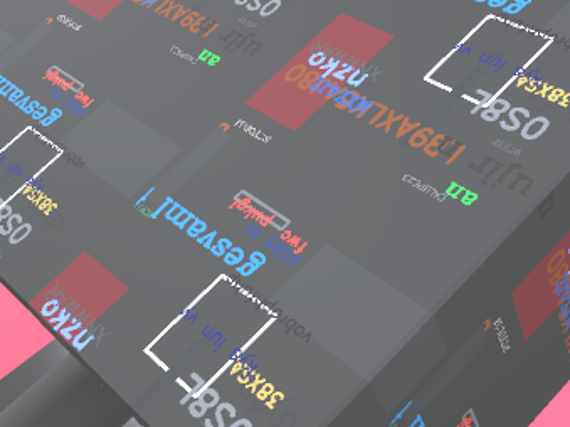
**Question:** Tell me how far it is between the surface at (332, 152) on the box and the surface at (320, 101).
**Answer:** 1.6 cm

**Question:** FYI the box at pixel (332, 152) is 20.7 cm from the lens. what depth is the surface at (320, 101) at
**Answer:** 21.8 cm

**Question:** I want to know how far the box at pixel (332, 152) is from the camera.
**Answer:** 20.7 cm

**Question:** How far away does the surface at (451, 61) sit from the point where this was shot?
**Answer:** 21.2 cm

